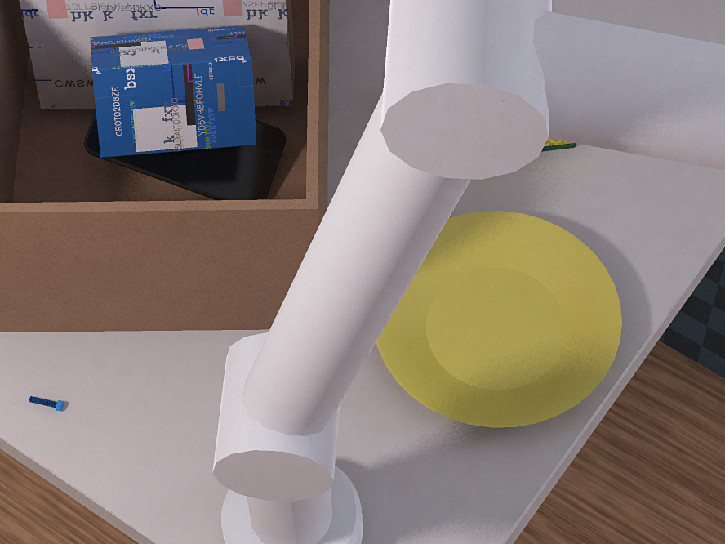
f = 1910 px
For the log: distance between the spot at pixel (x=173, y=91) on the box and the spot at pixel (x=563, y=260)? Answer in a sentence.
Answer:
That's roughly 326 millimeters.
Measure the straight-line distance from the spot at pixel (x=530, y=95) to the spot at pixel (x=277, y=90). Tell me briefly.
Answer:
Straight line: 717 millimeters.
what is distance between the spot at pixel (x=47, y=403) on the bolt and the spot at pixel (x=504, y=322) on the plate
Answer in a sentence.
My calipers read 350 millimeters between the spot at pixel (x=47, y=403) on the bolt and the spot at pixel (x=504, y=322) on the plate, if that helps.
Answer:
It's 350 millimeters, as stated.
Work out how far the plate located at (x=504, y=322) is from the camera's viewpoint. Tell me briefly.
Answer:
1462 millimeters from the camera.
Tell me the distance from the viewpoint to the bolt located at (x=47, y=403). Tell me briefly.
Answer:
1432 millimeters.
